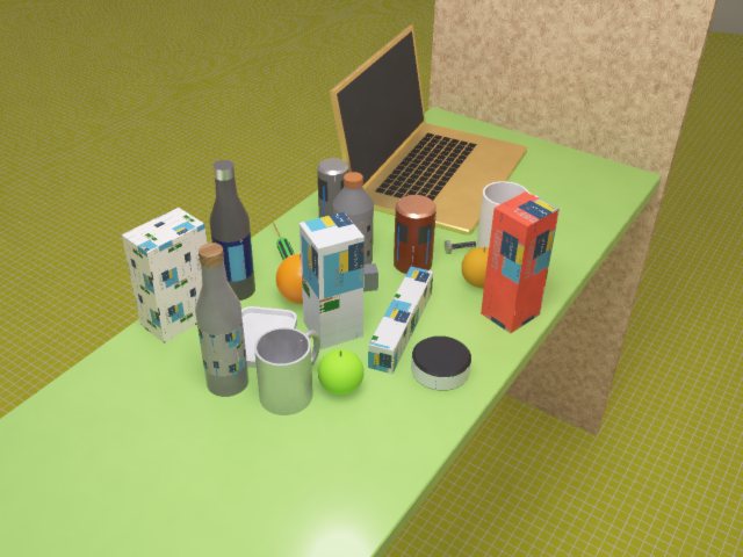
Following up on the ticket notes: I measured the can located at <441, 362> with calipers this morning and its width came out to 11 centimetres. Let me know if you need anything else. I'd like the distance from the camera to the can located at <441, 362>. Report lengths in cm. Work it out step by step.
Actual size = 11.0 cm (from the question)
Endpoints: (411, 363), (470, 363)
Size in the image = 470 - 411 = 59 px
Focal length ≈ 820 px
Distance from the camera = focal length * actual size / size in the image = 820 * 11.0 / 59 = 152.9 cm
